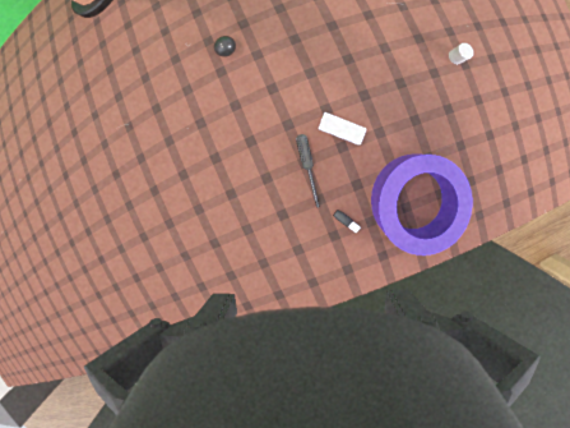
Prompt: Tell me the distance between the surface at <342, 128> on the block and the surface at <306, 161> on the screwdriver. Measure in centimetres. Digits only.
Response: 5.6

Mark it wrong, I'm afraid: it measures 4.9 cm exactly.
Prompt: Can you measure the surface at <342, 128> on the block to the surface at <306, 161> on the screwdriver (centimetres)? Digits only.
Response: 4.9

